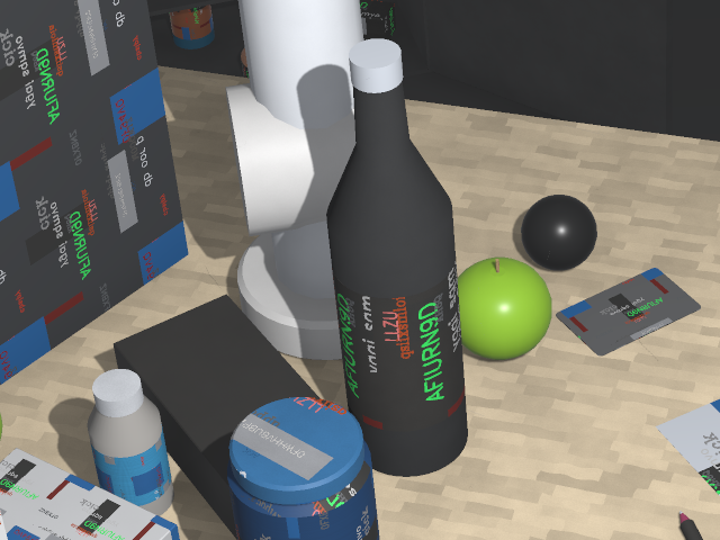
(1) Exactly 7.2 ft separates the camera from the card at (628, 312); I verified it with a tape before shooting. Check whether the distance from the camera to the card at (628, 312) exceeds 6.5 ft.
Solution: yep
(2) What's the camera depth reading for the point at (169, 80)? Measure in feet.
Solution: 8.4 ft
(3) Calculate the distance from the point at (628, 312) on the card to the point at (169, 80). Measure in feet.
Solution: 2.1 ft
